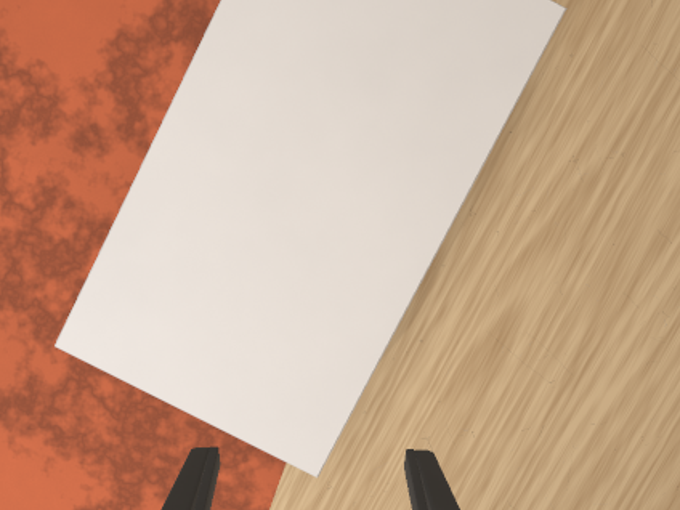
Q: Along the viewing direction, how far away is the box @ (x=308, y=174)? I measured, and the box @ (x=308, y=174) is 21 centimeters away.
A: 21 centimeters
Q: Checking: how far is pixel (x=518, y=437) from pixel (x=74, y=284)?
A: 23.9 centimeters
